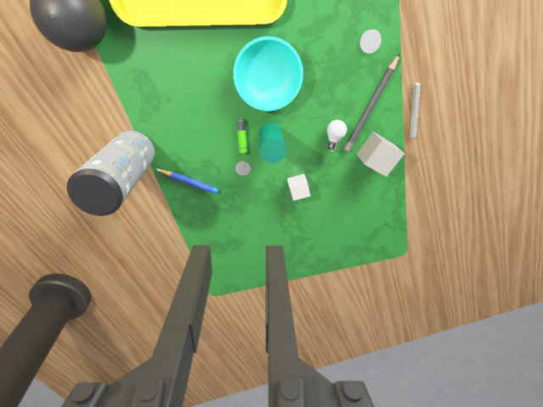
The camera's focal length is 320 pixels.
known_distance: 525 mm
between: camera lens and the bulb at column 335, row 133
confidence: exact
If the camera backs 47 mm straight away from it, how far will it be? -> That comes to 572 mm.
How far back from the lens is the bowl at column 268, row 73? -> 499 mm.
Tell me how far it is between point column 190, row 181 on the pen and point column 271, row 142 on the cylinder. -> Straight line: 187 mm.
